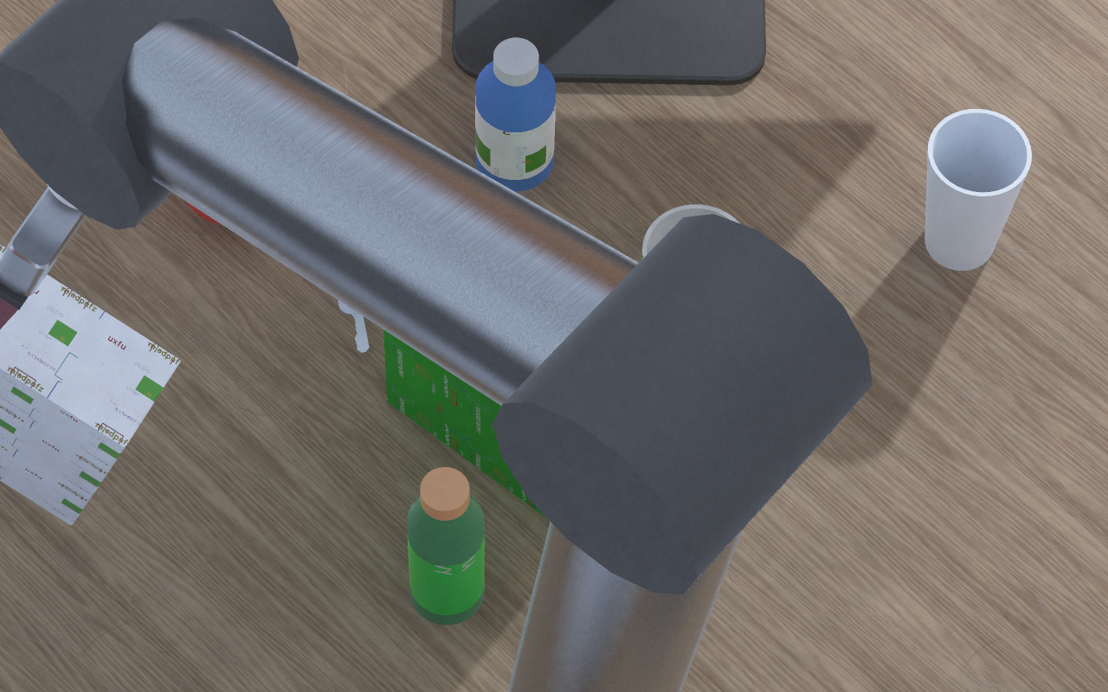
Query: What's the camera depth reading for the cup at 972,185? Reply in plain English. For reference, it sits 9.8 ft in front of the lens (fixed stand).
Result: 9.8 ft, going by the figure you gave.
